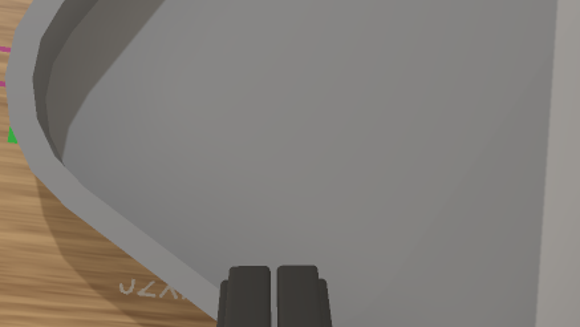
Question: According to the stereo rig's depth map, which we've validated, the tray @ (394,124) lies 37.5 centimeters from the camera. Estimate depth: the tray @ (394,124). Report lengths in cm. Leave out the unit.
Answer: 37.5

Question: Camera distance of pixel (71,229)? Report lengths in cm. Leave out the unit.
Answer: 35.2

